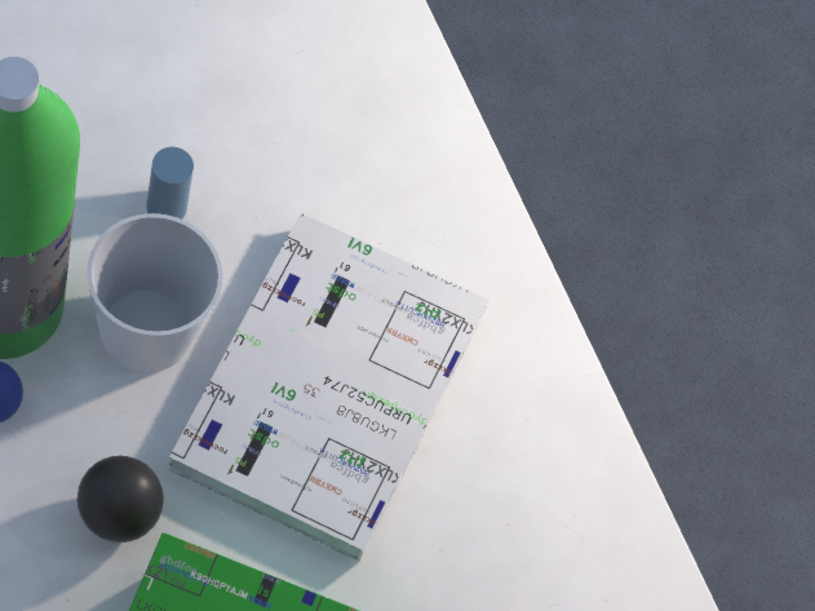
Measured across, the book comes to 14 centimetres.
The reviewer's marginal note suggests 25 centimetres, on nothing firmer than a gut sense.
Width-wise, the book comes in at 14 centimetres.
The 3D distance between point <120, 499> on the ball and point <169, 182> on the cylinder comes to 23 centimetres.
